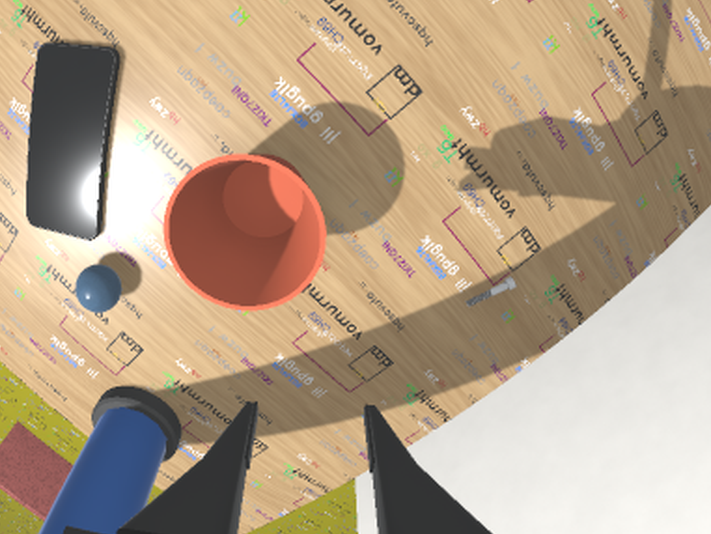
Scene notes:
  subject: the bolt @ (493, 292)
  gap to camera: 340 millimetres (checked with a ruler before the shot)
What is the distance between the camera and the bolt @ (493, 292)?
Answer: 340 millimetres.
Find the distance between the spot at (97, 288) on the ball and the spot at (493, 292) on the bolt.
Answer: 299 millimetres.
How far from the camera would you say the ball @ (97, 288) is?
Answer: 292 millimetres.
